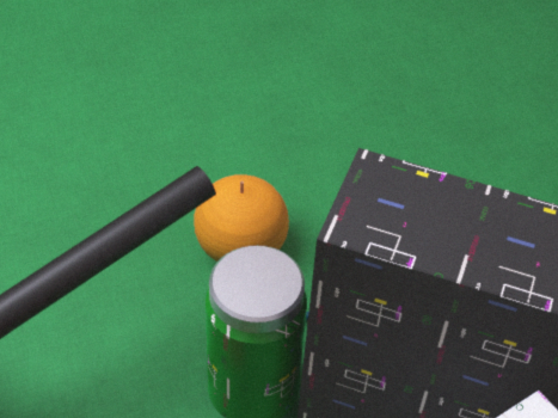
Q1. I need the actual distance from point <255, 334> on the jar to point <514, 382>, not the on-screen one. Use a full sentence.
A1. As the crow flies, point <255, 334> on the jar to point <514, 382> is 14.8 cm.

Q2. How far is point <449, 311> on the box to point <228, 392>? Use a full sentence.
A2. The distance from point <449, 311> on the box to point <228, 392> is 18.4 cm.

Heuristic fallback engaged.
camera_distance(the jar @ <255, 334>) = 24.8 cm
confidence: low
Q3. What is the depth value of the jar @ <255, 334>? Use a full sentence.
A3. The distance from the camera to the jar @ <255, 334> is 56.6 cm.

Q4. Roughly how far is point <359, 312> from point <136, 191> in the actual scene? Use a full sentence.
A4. As the crow flies, point <359, 312> to point <136, 191> is 31.4 cm.

